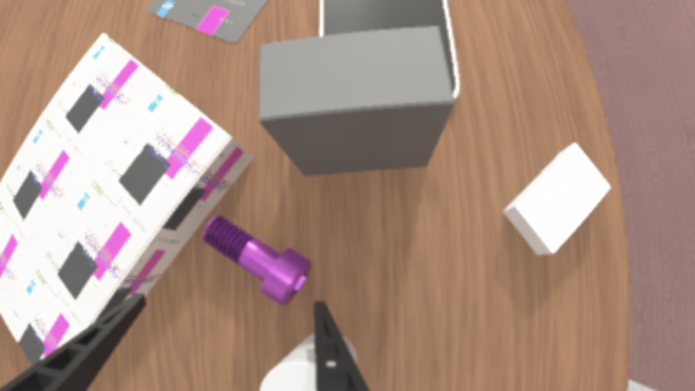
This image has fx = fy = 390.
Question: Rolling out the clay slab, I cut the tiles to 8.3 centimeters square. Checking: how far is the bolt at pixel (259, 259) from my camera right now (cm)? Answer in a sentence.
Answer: The scene depth at the bolt at pixel (259, 259) is 16.5 centimeters.

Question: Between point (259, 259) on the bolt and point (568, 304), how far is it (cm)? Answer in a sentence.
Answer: The segment joining point (259, 259) on the bolt and point (568, 304) has a length of 15.3 centimeters.

